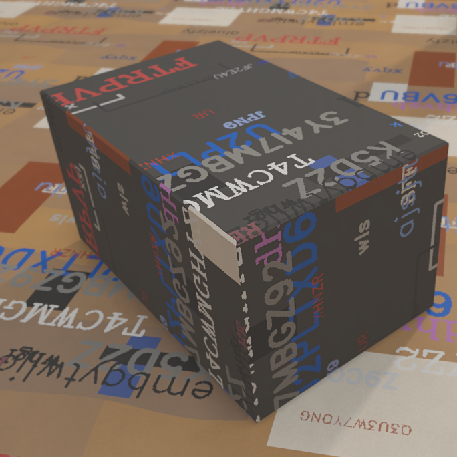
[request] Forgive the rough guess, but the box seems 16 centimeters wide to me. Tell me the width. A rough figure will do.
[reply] about 14 centimeters
